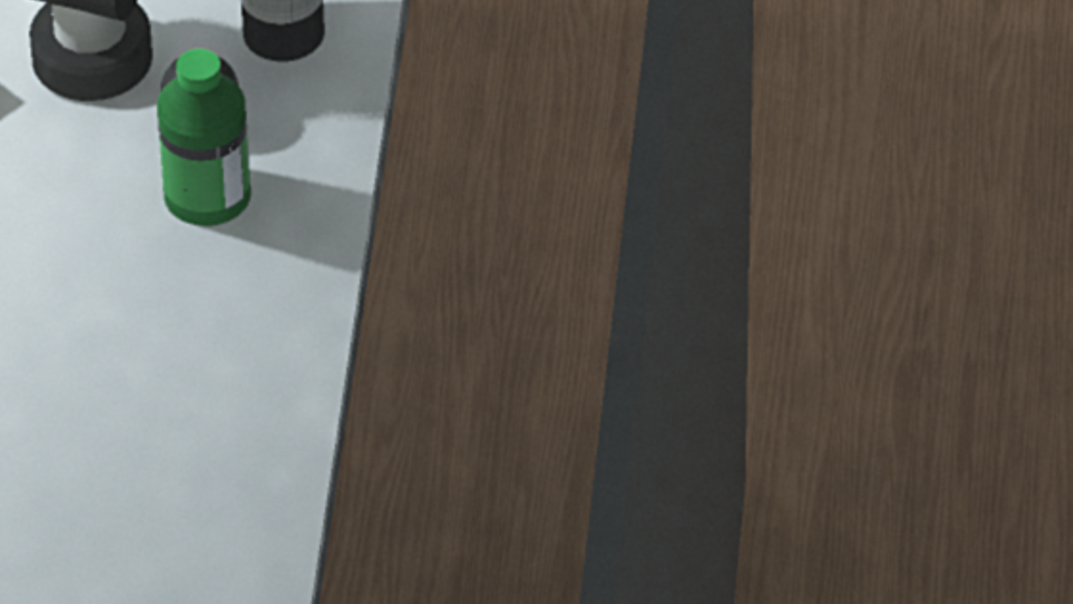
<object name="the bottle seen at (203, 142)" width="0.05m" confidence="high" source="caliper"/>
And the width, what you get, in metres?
0.05m
